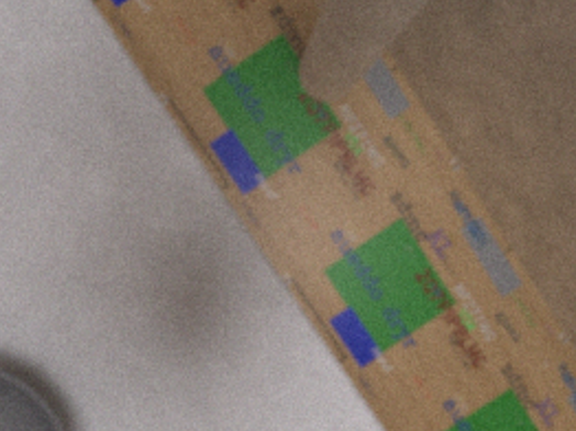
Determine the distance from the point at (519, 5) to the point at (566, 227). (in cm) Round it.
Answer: 30 cm
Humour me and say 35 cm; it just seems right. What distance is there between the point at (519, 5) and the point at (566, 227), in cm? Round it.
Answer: 30 cm
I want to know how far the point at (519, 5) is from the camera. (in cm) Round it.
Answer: 59 cm
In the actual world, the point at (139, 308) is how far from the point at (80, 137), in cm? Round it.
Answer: 9 cm
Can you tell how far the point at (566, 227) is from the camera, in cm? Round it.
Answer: 75 cm
